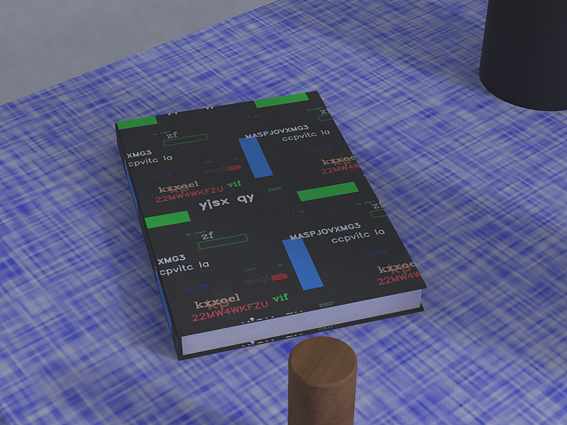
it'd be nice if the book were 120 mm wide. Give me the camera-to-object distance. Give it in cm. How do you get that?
True size ≈ 12.0 cm
Endpoints: (145, 241), (375, 194)
Size in the image = √((375 − 145)² + (241 − 194)²) = 235 px
Focal length ≈ 1090 px
Distance = focal length × true size / size in the image = 1090 × 12.0 / 235 = 55.7 cm
